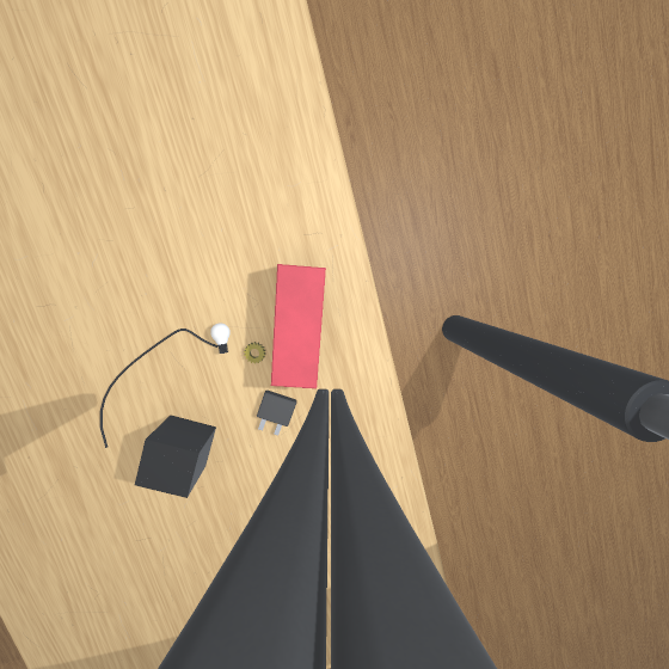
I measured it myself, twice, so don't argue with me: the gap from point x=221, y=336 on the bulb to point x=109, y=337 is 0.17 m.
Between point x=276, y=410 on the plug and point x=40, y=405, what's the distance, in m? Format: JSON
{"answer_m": 0.352}
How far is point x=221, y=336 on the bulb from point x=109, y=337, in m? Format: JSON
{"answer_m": 0.17}
